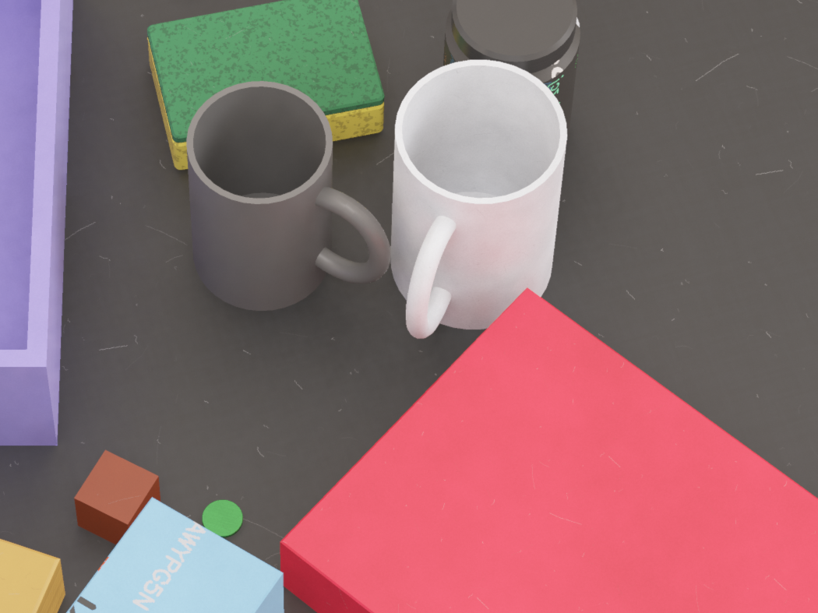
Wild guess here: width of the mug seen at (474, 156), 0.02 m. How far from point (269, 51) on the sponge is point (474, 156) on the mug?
Approximately 0.12 m.
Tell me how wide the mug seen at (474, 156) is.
Somewhere near 0.08 m.
